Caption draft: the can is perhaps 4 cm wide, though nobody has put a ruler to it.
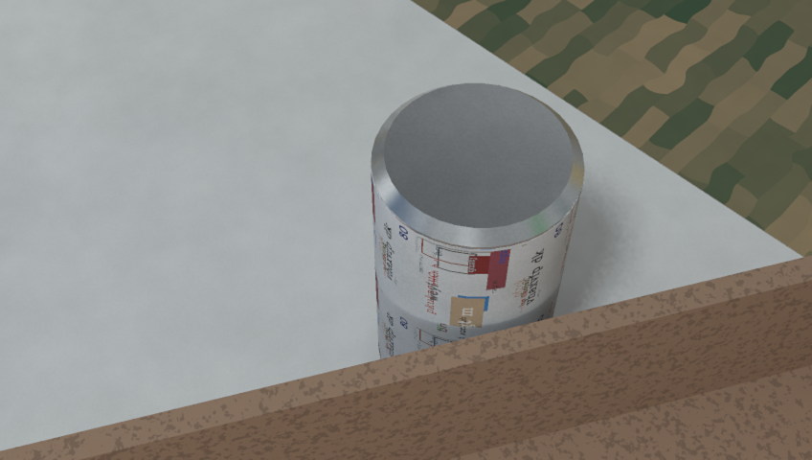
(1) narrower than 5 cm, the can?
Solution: No
